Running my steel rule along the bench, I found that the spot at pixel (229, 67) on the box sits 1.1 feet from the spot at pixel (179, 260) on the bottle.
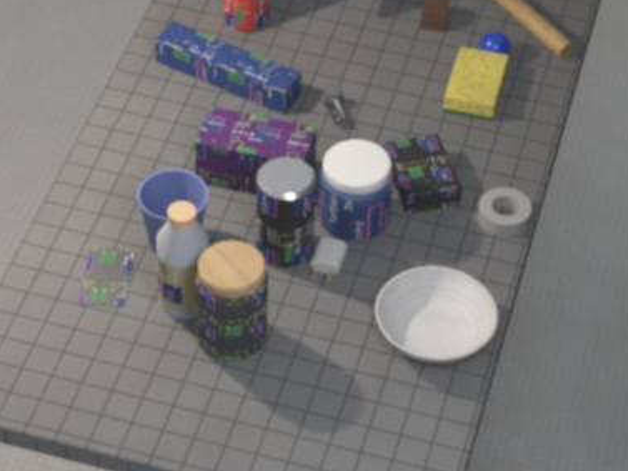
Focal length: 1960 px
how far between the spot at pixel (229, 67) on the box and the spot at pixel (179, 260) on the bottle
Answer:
1.1 feet
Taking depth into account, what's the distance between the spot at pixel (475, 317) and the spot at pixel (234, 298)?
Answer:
0.8 feet
